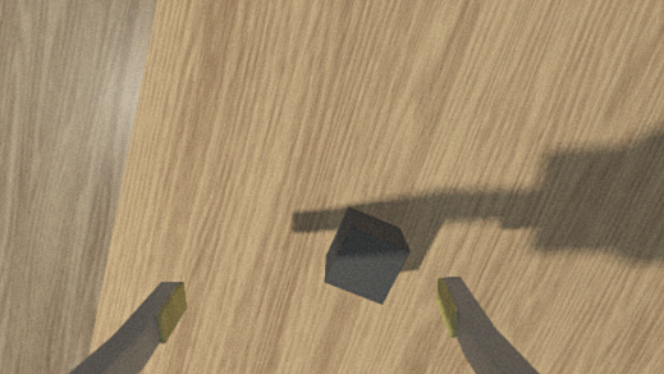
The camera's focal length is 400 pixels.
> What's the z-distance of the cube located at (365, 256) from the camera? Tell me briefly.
Roughly 180 mm.
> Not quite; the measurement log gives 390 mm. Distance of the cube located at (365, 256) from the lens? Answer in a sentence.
It's 390 mm away.
